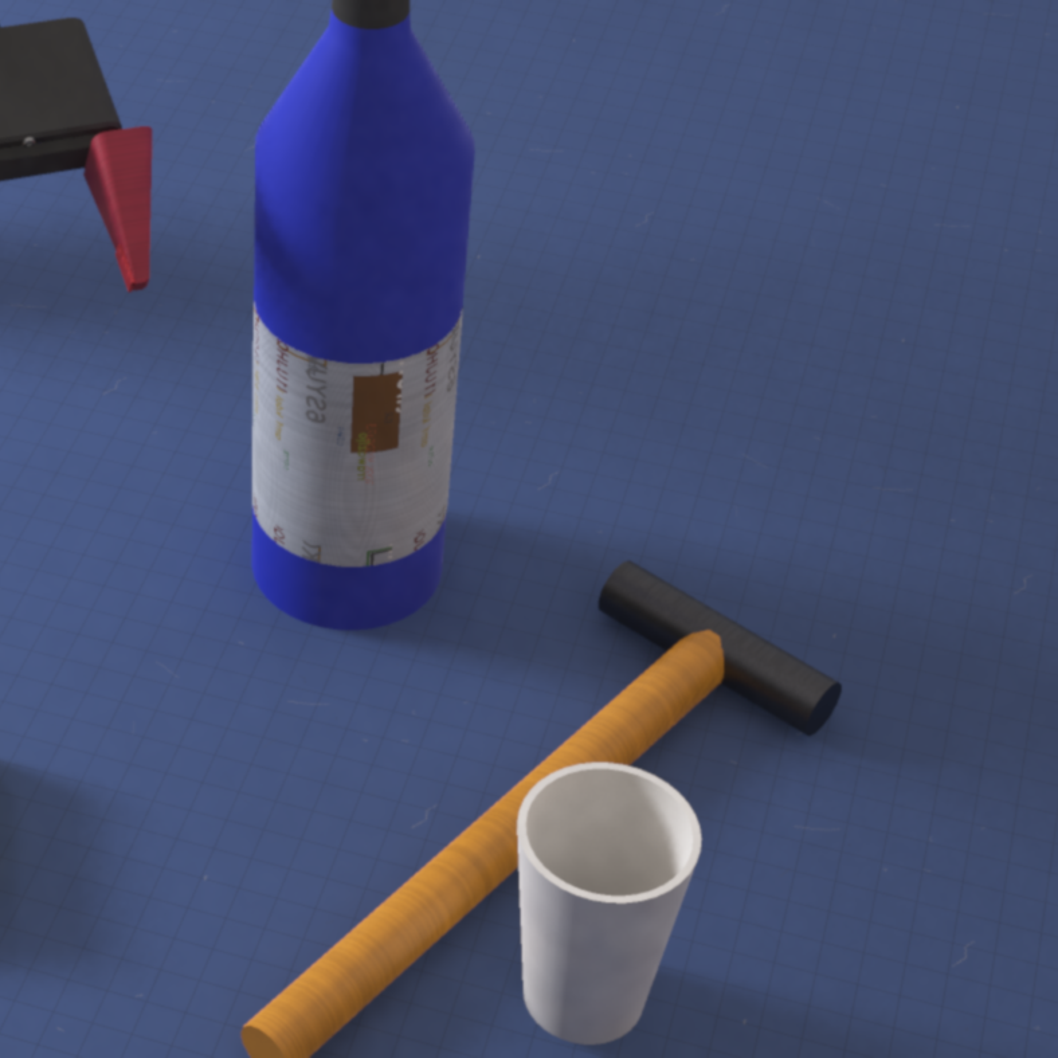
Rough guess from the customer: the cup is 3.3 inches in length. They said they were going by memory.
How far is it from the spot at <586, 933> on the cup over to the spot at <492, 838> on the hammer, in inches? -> 4.1 inches
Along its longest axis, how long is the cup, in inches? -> 4.3 inches
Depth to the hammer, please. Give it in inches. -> 40.5 inches
